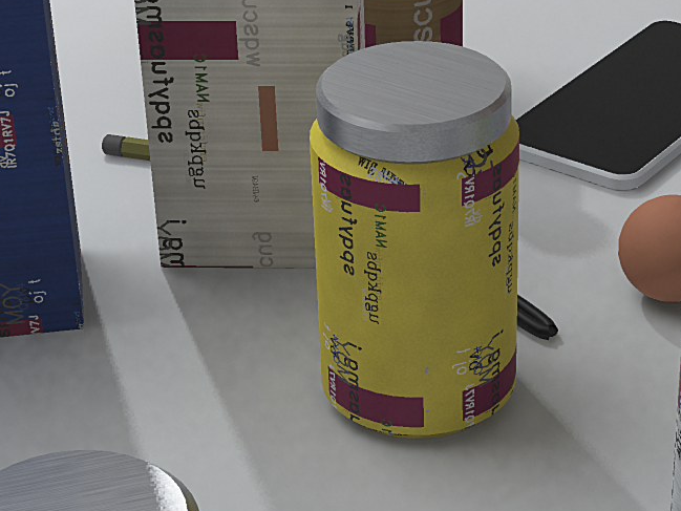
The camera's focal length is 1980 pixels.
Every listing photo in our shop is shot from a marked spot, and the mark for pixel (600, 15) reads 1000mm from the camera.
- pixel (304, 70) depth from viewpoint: 756mm.
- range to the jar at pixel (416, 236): 654mm.
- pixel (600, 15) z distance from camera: 1000mm.
